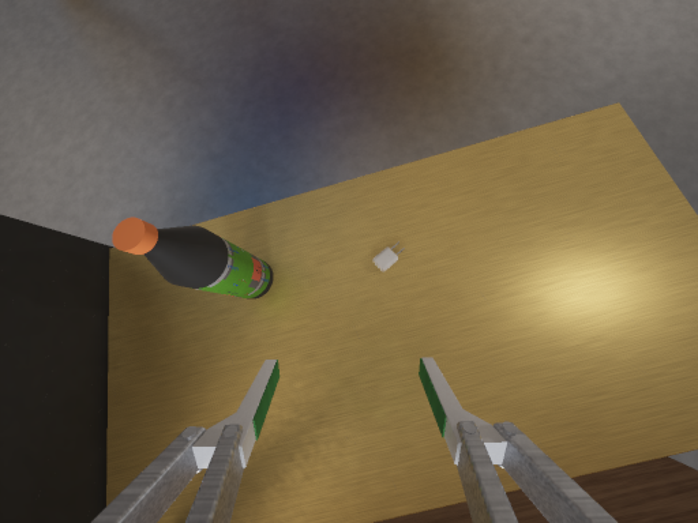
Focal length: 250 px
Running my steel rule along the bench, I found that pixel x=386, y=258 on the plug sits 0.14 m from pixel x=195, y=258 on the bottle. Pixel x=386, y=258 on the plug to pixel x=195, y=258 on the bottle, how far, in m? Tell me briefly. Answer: I get 0.14 m.
